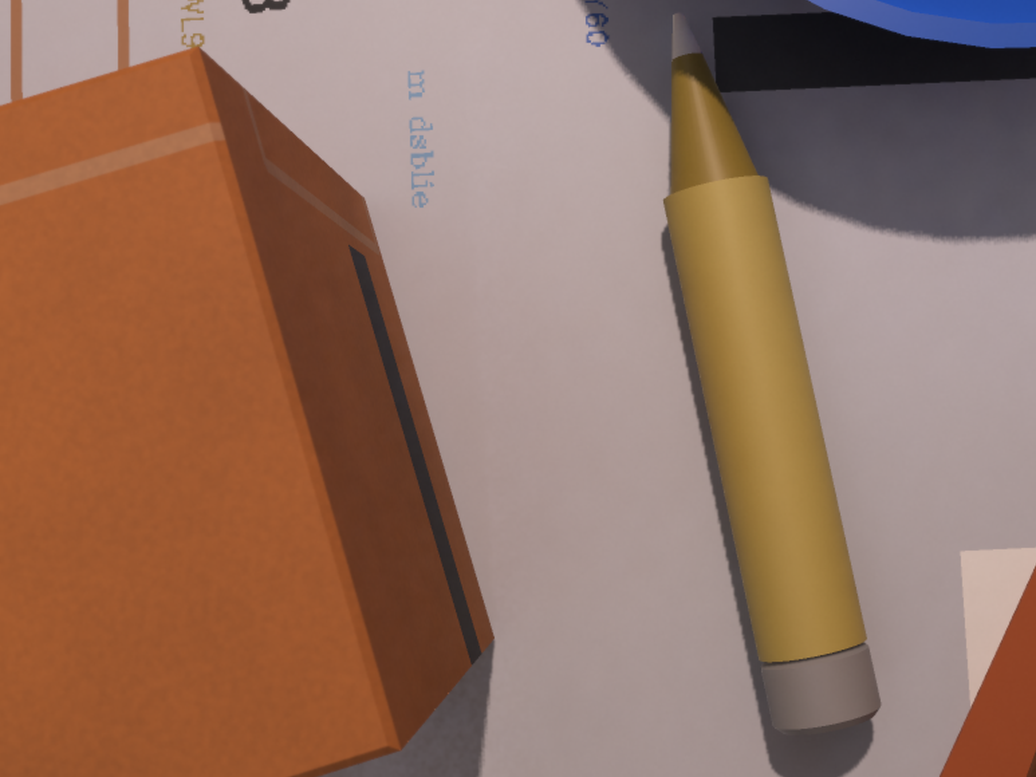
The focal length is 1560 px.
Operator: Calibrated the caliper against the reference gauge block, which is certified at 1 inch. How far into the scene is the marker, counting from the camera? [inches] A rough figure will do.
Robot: Roughly 8 inches from the viewpoint.
